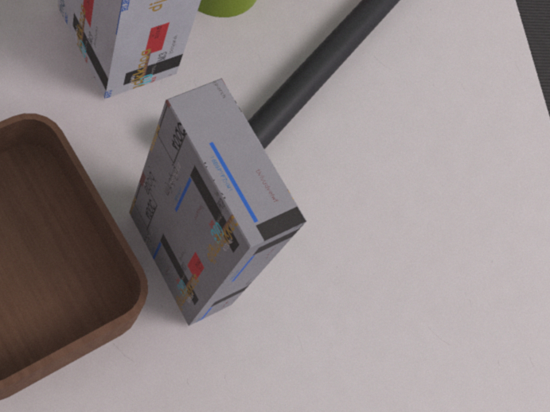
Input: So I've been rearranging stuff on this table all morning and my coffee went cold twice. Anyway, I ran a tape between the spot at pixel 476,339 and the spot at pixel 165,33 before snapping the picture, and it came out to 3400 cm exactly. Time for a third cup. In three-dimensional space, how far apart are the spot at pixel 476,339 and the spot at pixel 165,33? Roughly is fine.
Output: Roughly 33 cm. The 3400 cm figure must have the wrong number or unit.
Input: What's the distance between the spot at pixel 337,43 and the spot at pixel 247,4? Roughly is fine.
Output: about 8 cm
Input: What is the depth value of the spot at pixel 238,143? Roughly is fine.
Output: about 45 cm
